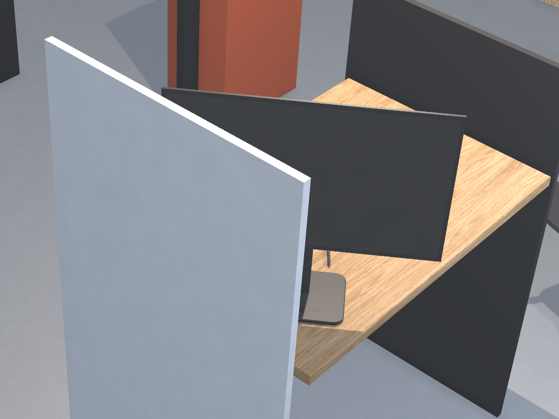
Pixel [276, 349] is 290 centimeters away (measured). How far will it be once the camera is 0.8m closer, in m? 2.1m
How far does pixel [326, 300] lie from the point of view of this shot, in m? about 3.24m
